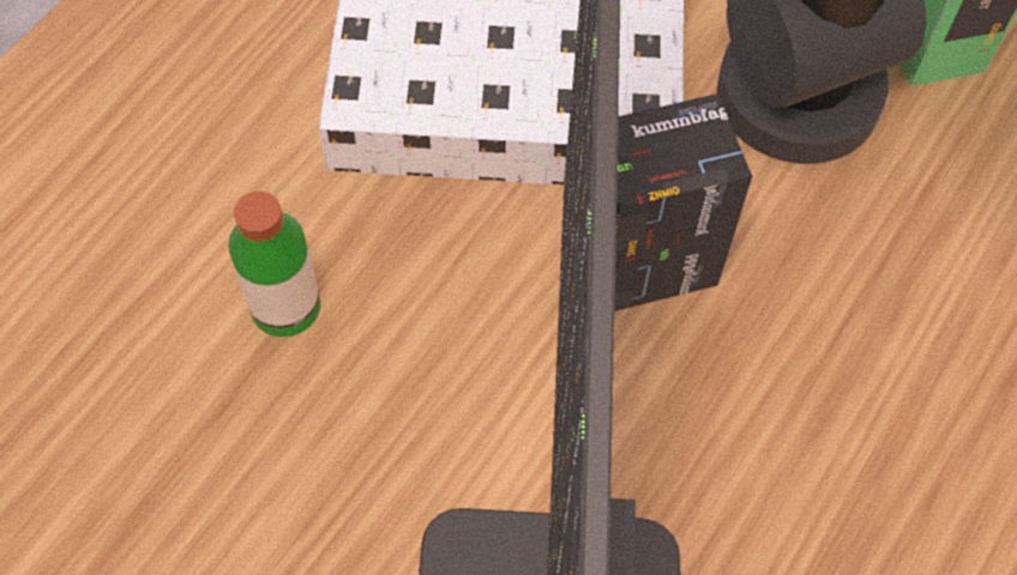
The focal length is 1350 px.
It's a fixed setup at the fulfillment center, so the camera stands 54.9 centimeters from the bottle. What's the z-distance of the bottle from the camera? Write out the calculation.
Depth ≈ 54.9 cm (given)
There's nothing to calculate: the depth is 54.9 cm.
